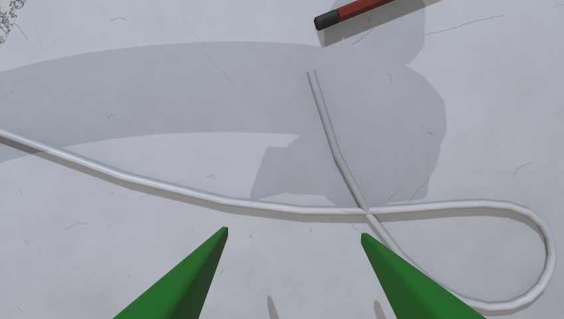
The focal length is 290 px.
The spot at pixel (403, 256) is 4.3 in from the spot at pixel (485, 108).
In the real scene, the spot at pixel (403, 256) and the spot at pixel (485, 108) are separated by 4.3 in, point to point.
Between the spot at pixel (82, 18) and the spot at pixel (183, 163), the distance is 4.1 in.
